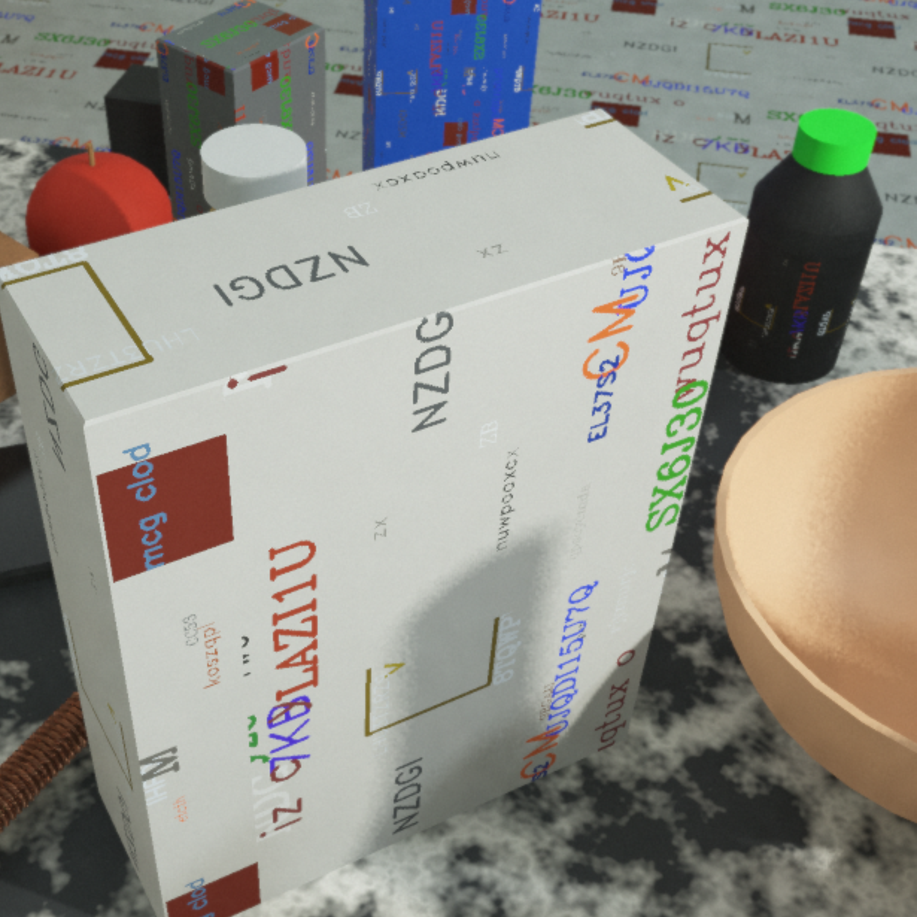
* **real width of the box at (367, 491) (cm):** 17.9
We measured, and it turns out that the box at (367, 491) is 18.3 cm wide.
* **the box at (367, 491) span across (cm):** 18.3
